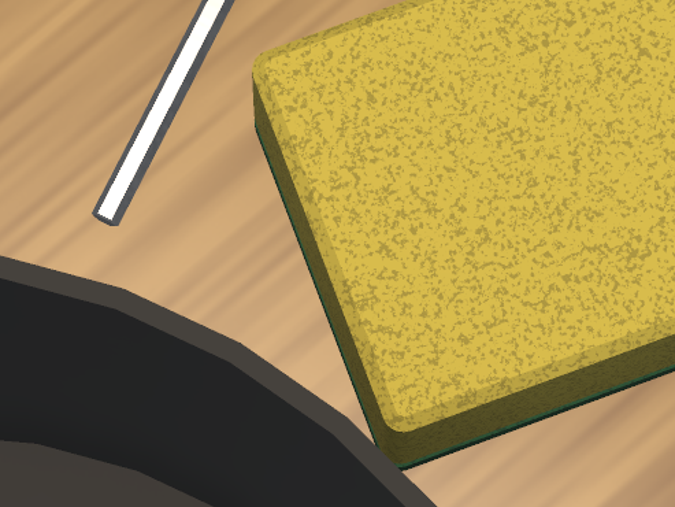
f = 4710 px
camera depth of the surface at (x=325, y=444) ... 63.8 centimeters
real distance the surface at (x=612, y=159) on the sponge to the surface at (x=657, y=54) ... 1.8 centimeters
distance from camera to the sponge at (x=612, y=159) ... 71.6 centimeters
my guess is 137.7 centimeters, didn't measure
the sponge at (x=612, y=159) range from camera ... 71.6 centimeters
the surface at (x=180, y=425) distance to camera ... 68.8 centimeters
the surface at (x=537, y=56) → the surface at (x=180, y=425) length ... 8.3 centimeters
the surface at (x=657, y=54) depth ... 71.9 centimeters
